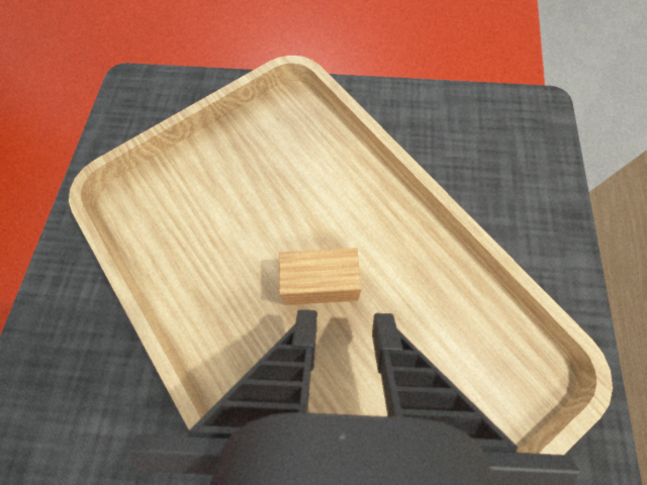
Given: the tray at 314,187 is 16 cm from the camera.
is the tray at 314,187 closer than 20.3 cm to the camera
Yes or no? Yes
